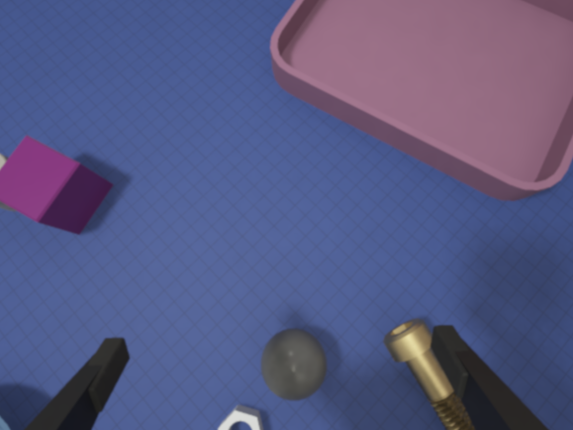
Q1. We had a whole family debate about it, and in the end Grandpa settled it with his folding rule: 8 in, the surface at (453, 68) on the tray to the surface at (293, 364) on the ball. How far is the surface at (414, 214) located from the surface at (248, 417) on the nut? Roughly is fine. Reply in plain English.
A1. Straight-line distance, the surface at (248, 417) on the nut to the surface at (414, 214): 5 in.

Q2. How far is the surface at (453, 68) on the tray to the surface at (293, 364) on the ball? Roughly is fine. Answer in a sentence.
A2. Between the surface at (453, 68) on the tray and the surface at (293, 364) on the ball, the distance is 8 in.

